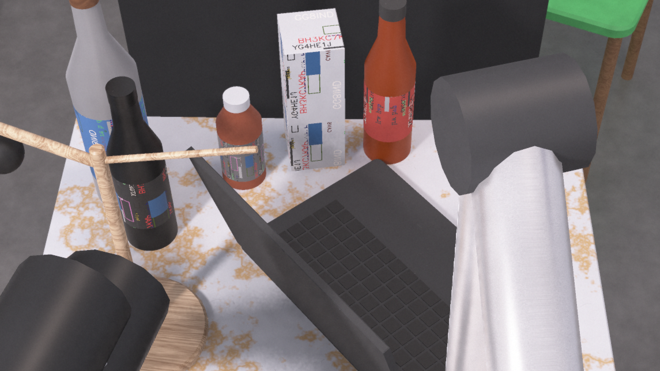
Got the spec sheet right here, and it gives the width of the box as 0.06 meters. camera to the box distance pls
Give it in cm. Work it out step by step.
True size ≈ 6.0 cm (your figure)
Opposite edges: (282, 91), (344, 87)
Size in the image = √((344 − 282)² + (91 − 87)²) = 62 px
Focal length ≈ 1090 px
Distance from the camera = focal length × true size / size in the image = 1090 × 6.0 / 62 = 105.5 cm
